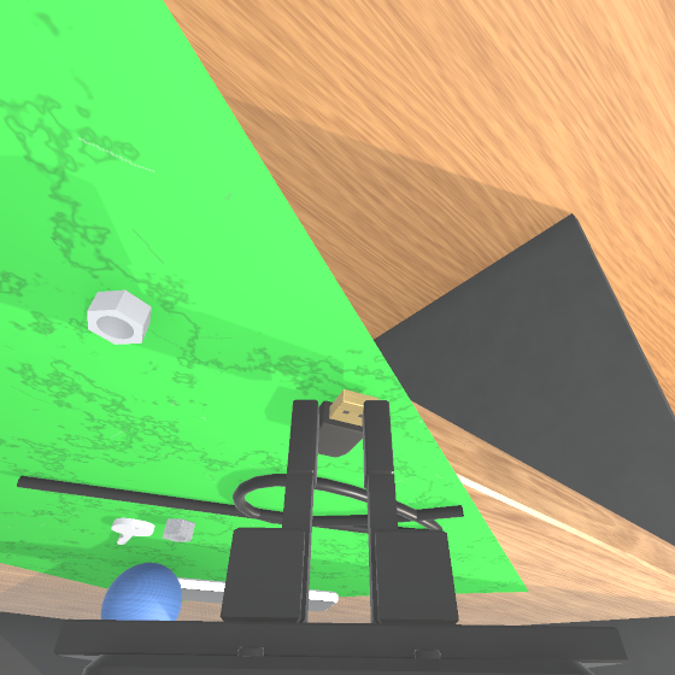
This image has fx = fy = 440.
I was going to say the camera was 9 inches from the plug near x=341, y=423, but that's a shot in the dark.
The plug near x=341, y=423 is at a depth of 6 inches.
